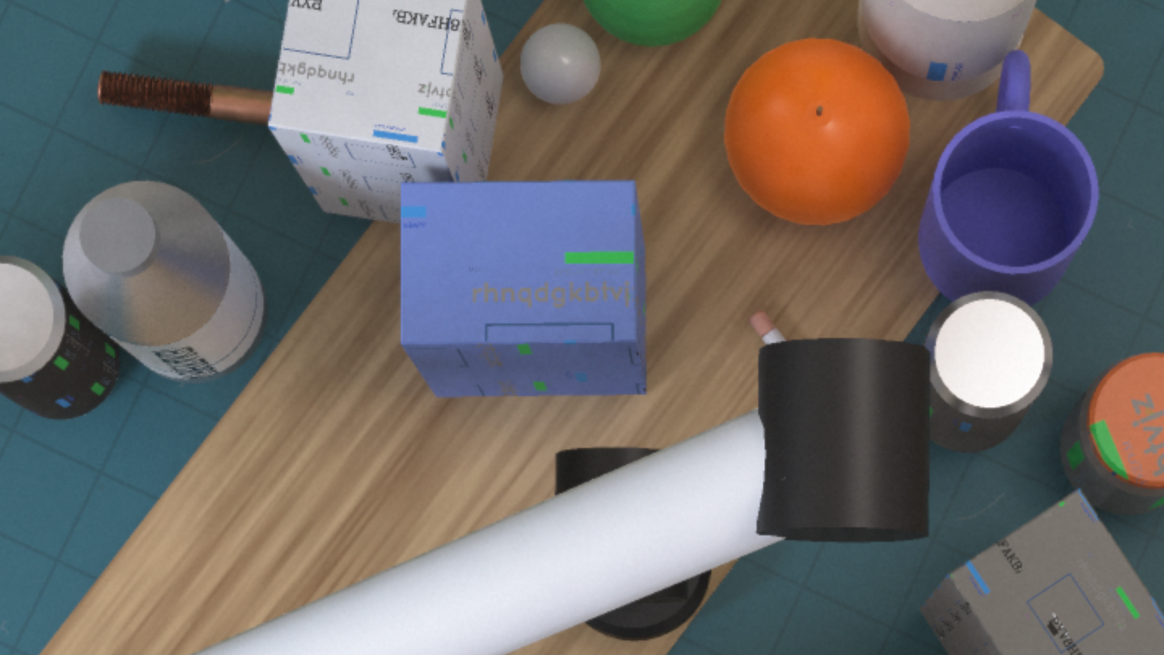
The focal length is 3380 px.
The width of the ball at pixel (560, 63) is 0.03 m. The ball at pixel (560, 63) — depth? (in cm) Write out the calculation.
Real span ~ 3.0 cm (as stated)
Opposite edges: (521, 64), (598, 64)
Apparent span = 598 - 521 = 77 px
Depth = focal length * real span / apparent span = 3380 * 3.0 / 77 = 131.7 cm
